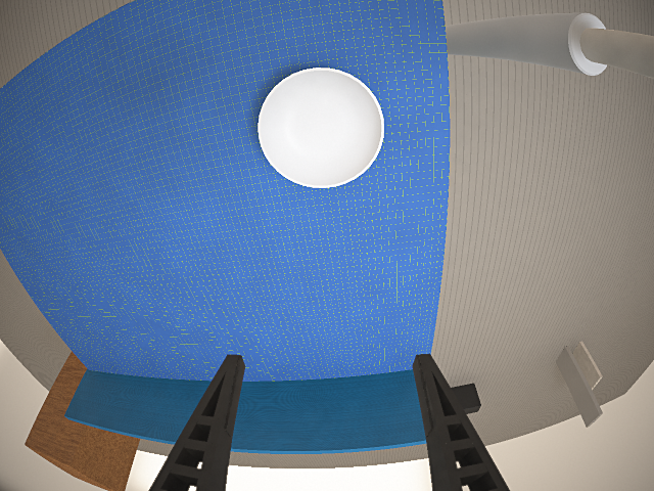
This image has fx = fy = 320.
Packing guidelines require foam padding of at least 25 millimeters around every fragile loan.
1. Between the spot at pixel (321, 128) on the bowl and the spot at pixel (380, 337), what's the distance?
395 millimeters
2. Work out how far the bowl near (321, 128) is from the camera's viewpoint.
363 millimeters
